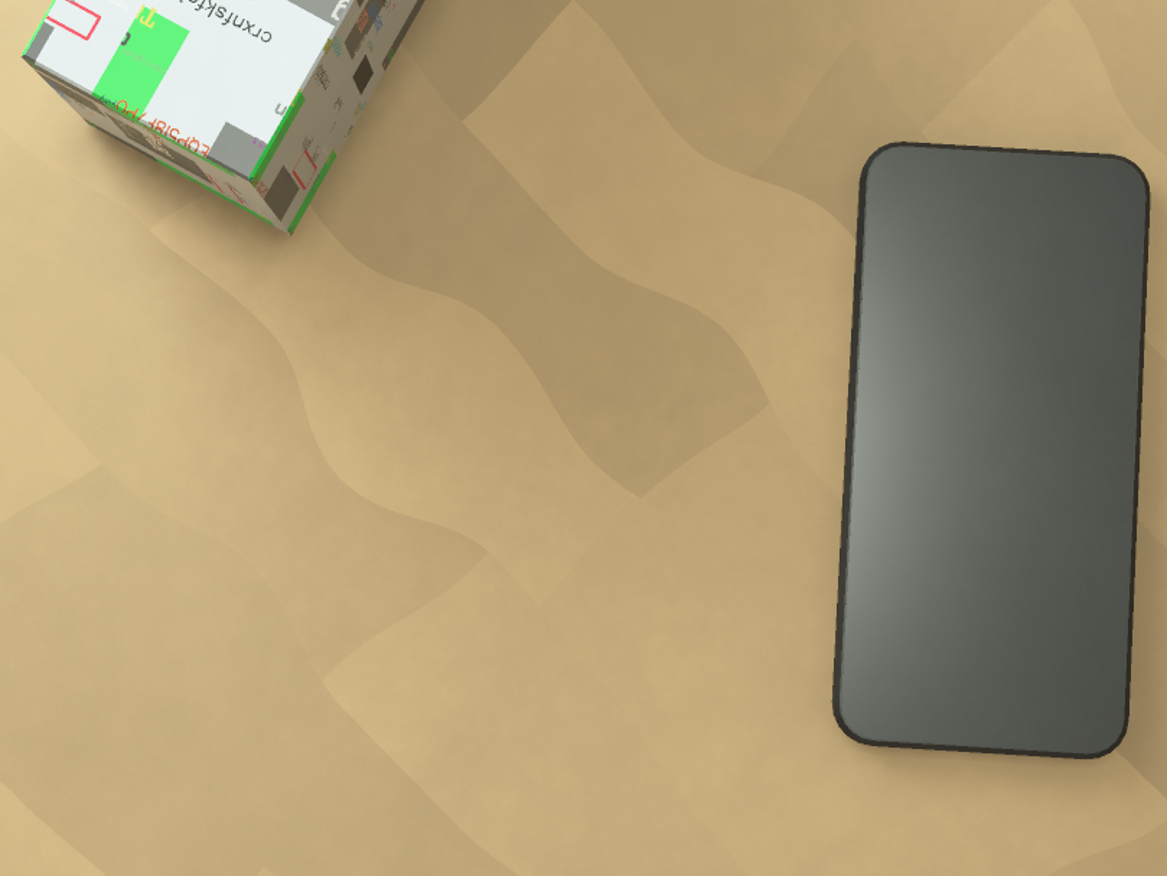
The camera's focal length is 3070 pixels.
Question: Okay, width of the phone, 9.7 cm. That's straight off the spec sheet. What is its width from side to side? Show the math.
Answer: Real size: about 9.7 cm (as stated)
There's nothing to calculate: the width is 9.7 cm.
